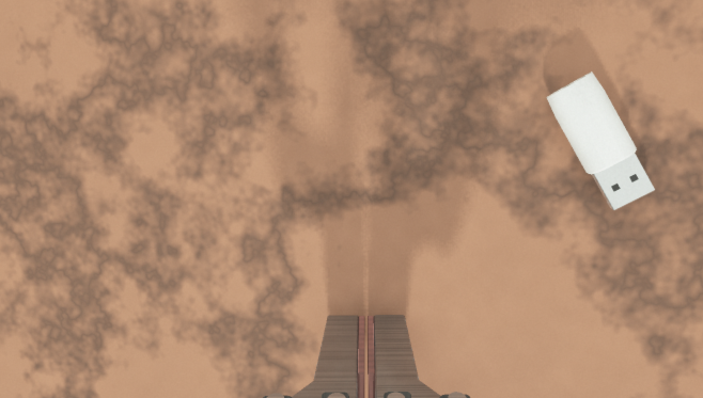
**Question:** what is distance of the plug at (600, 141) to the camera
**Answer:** About 14.9 cm.

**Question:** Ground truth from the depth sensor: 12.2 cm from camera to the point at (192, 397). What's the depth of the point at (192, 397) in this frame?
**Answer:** 12.2 cm.

